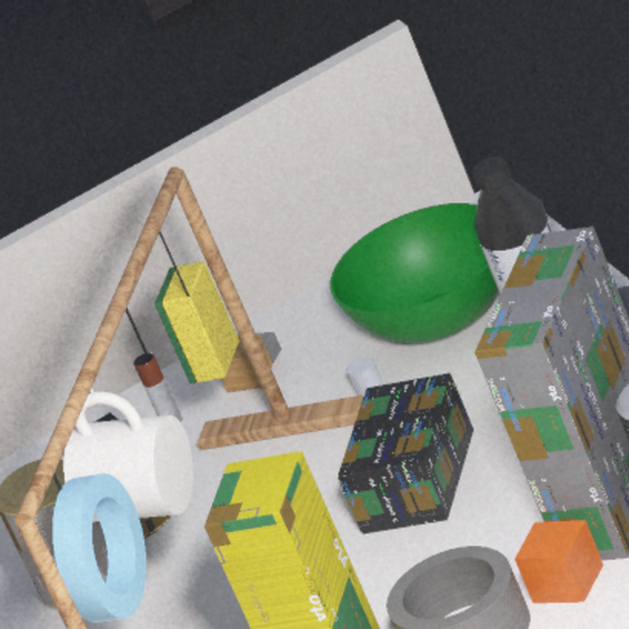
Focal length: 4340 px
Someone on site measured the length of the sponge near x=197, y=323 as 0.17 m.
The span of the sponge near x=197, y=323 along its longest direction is 0.17 m.
